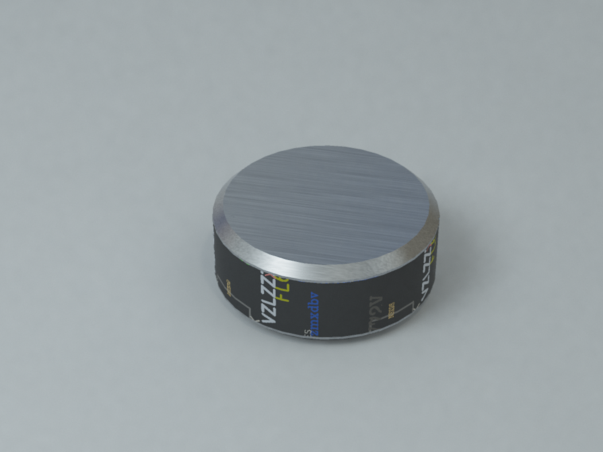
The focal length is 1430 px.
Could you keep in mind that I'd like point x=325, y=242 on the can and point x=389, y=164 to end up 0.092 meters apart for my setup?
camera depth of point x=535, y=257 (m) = 0.563
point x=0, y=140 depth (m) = 0.631
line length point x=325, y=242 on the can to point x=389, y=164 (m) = 0.056
